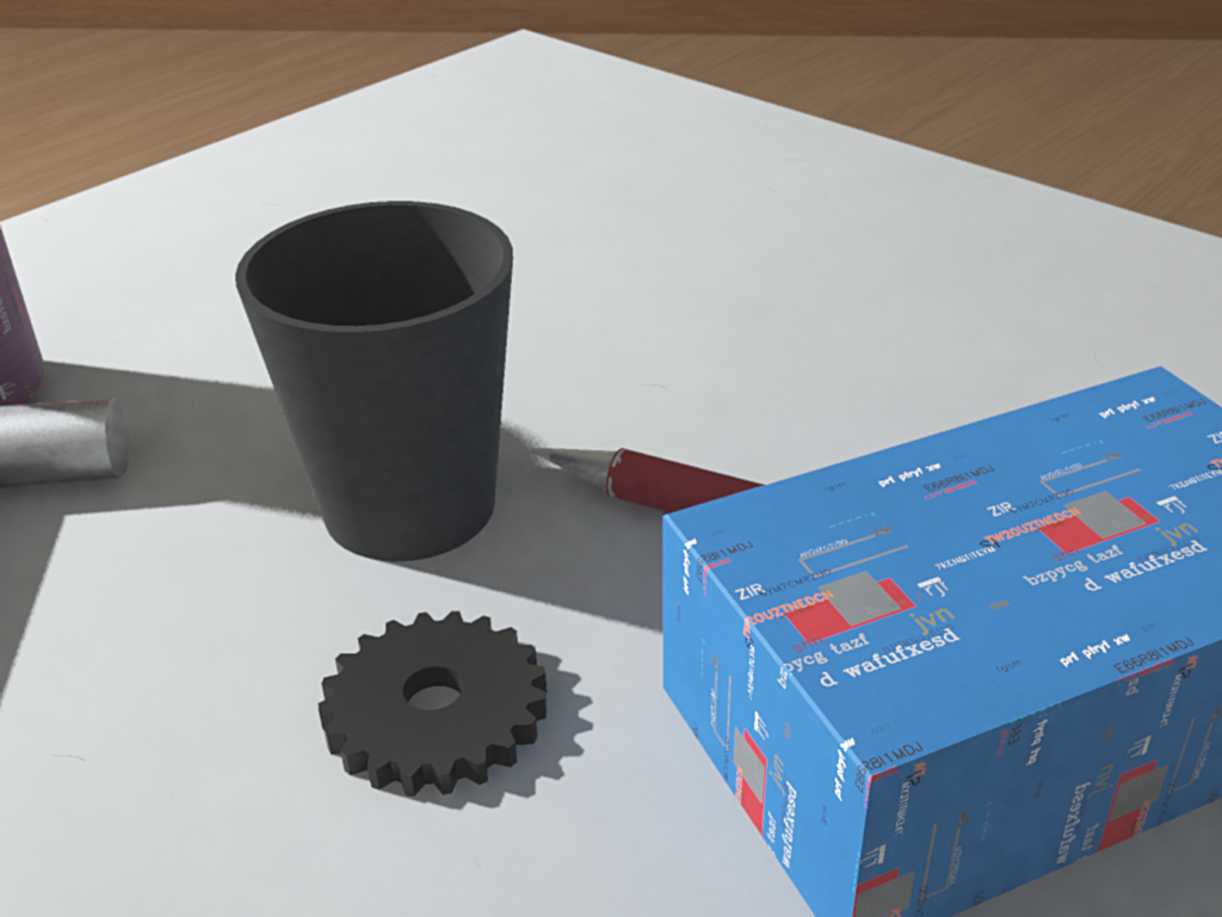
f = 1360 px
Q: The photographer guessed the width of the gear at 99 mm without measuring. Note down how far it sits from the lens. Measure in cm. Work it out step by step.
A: True span ≈ 6.1 cm
Endpoints: (317, 707), (545, 698)
Span in pixels = sqrt((545 - 317)^2 + (707 - 698)^2) = 228 px
Depth = focal length * true span / span in pixels = 1360 * 6.1 / 228 = 36.4 cm
